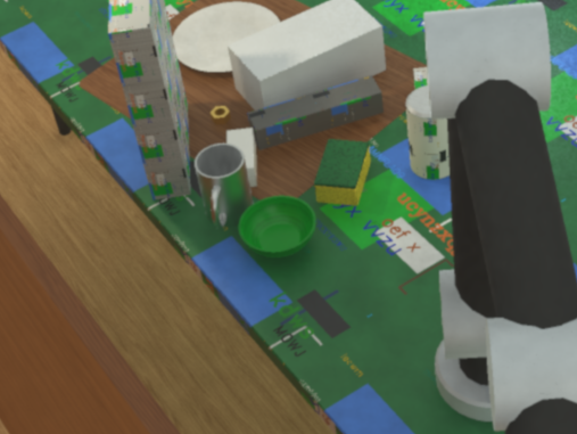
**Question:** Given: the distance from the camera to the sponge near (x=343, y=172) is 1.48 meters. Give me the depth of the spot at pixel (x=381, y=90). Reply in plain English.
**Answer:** The spot at pixel (x=381, y=90) has a depth from the camera of 1.62 meters.

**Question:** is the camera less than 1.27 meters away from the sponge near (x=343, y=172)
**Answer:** No.

